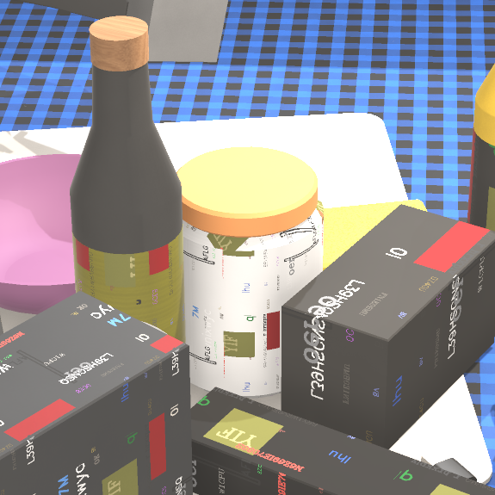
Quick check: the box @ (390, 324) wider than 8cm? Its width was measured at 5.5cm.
Nope
